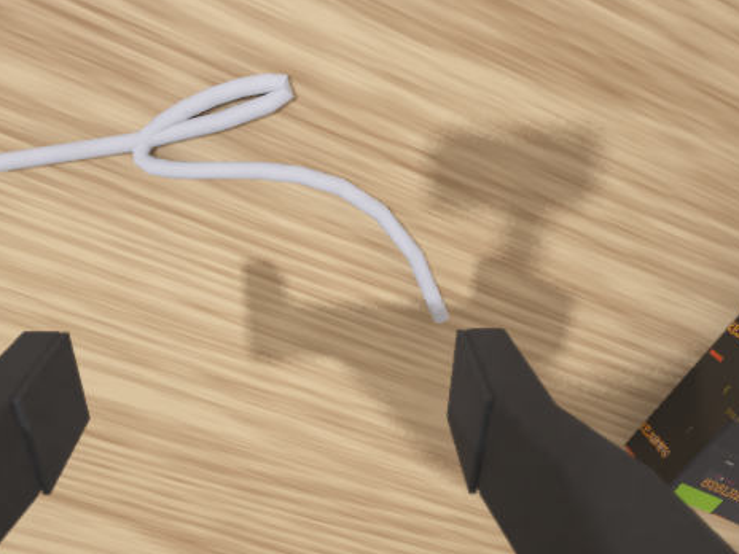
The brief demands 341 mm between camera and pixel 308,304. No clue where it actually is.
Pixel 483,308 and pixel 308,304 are 73 mm apart.
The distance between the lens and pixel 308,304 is 230 mm.
